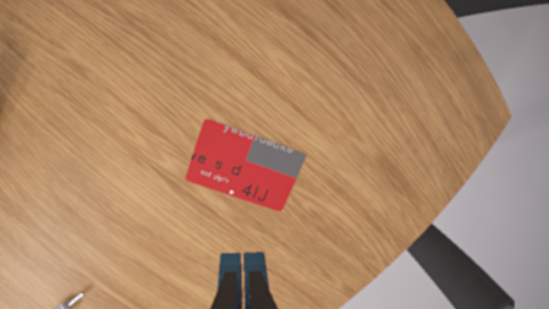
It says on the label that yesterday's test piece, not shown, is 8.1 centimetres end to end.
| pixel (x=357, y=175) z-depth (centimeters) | 24 |
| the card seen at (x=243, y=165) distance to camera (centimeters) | 22.5 |
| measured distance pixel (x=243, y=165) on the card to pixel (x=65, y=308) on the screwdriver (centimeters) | 27 |
